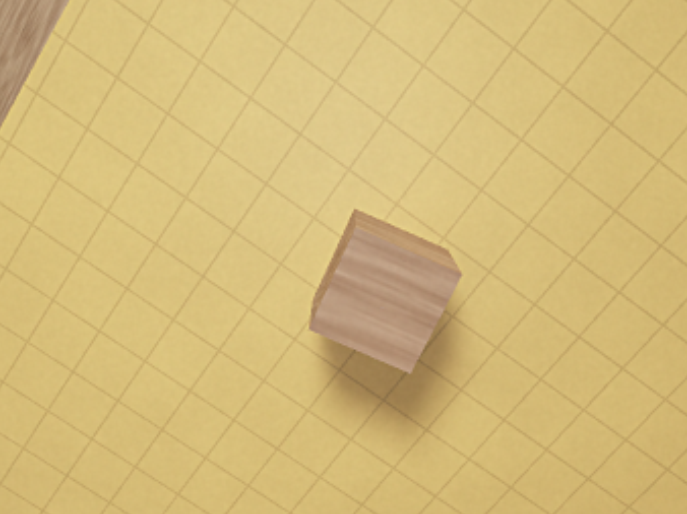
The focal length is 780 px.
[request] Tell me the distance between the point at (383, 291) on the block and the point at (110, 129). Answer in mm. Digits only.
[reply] 161
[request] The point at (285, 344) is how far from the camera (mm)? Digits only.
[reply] 417
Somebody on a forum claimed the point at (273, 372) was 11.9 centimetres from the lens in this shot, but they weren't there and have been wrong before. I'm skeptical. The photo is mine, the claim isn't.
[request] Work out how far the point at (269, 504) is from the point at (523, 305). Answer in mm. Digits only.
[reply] 182
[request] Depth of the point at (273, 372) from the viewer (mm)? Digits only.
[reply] 421
